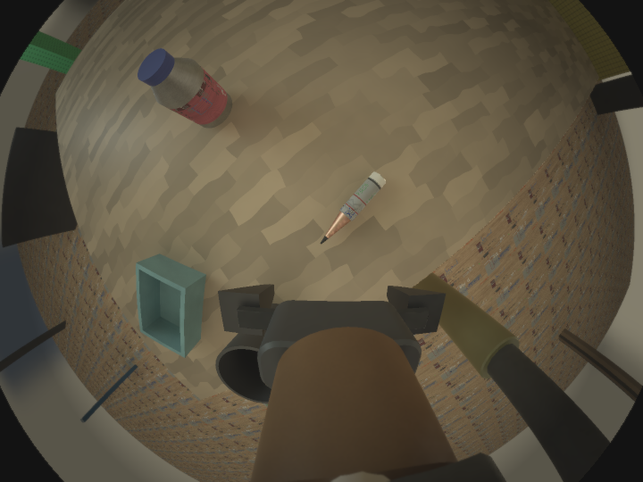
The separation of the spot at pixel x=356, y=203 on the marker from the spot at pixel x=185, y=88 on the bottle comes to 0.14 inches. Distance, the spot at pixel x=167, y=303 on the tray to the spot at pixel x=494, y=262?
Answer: 52.2 inches
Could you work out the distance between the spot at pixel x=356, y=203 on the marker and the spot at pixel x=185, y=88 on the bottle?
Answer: 0.14 inches can't be right. It looks like about 7.4 inches.
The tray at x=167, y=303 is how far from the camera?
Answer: 9.7 inches
